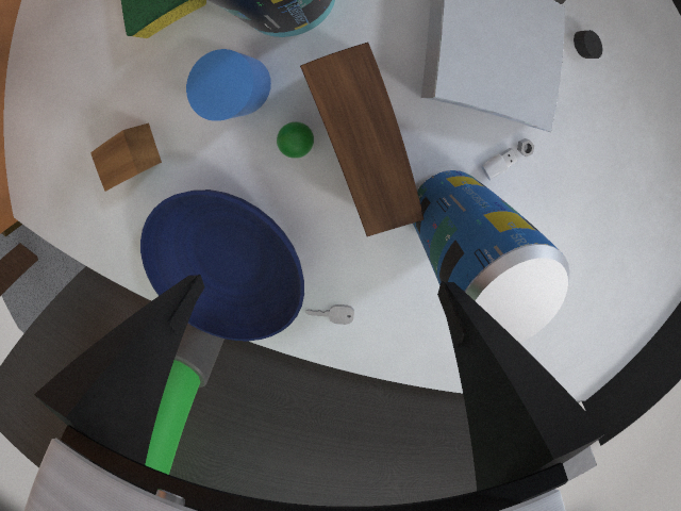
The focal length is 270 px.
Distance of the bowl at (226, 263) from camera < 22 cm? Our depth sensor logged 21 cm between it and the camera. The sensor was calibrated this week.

Yes.

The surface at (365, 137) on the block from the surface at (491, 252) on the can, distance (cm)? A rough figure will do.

8 cm.

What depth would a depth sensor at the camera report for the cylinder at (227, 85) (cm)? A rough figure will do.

11 cm.

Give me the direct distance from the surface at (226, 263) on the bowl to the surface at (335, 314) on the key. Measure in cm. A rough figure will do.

10 cm.

